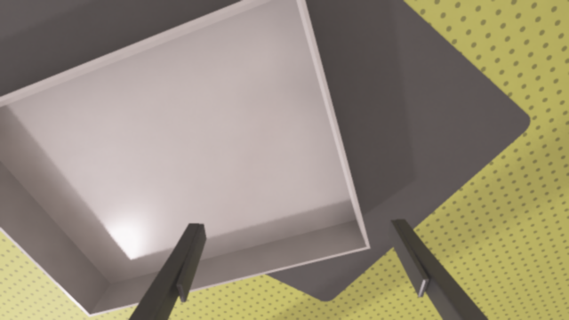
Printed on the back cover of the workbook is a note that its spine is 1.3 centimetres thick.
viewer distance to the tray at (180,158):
22.5 centimetres
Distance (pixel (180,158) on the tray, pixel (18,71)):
12.7 centimetres
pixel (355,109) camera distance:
21 centimetres
